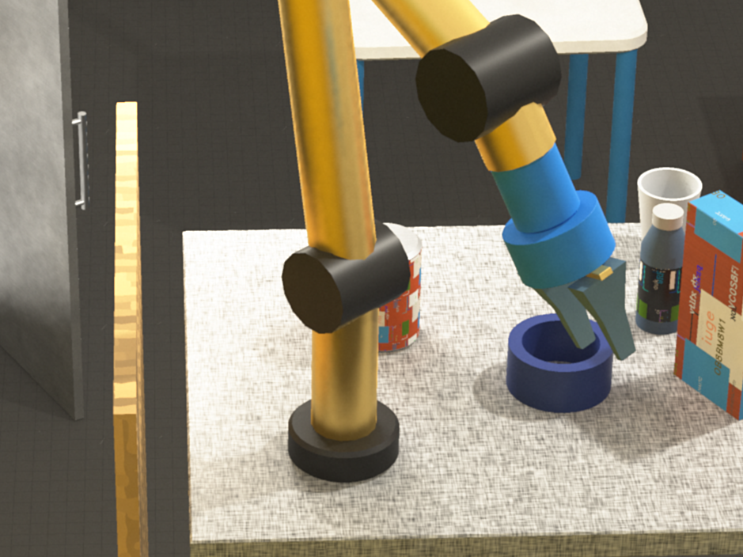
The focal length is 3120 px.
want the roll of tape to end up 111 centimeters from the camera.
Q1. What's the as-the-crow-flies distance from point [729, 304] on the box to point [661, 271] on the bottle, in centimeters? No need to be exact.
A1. 14 centimeters.

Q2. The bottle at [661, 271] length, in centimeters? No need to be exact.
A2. 14 centimeters.

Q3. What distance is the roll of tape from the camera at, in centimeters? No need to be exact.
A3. 298 centimeters.

